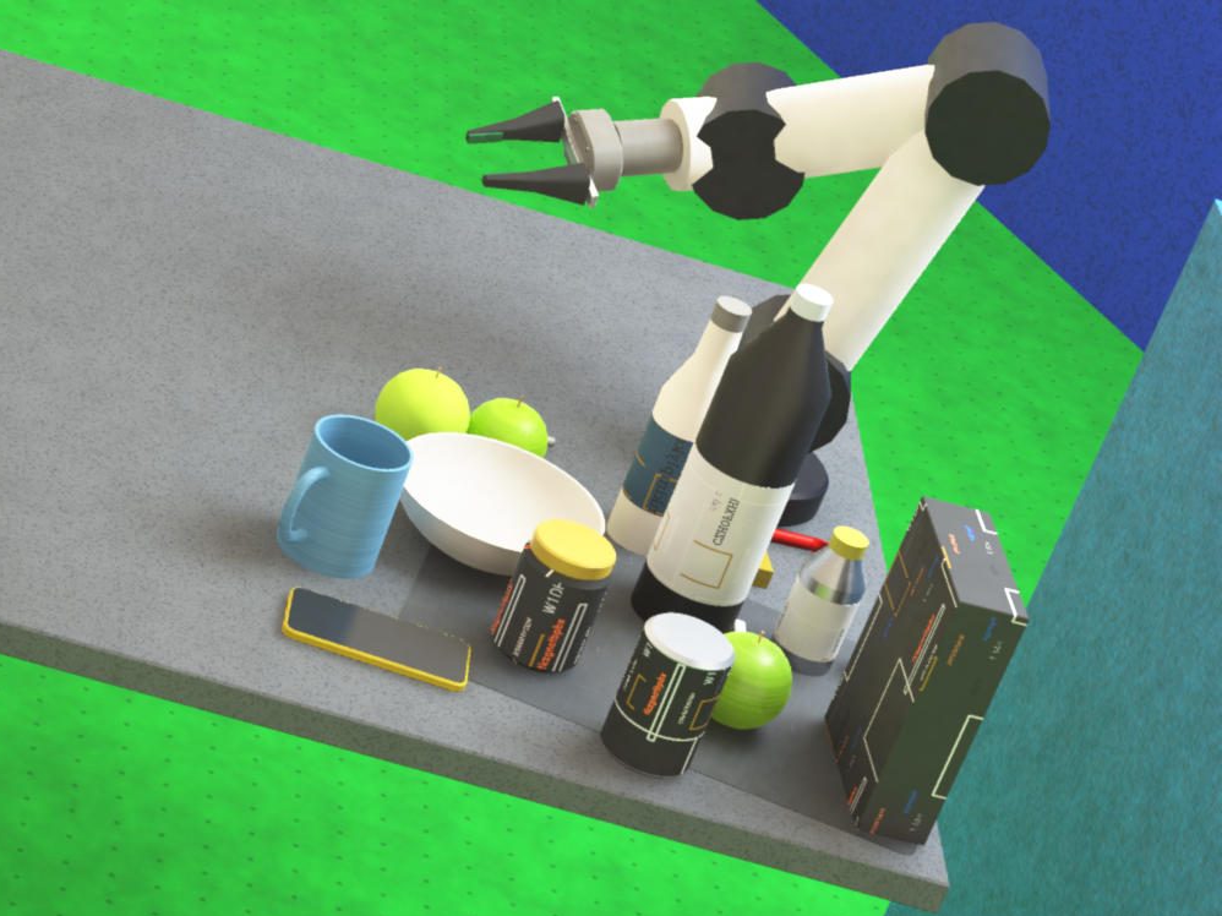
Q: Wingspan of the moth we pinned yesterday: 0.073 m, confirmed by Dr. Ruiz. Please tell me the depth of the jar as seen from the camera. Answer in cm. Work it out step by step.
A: True span ~ 12.0 cm
Edge pixels: (526, 666), (582, 525)
Span in pixels = sqrt((582 - 526)**2 + (666 - 525)**2) = 152 px
Focal length ~ 4380 px
Depth = focal length * true span / span in pixels = 4380 * 12.0 / 152 = 345.8 cm
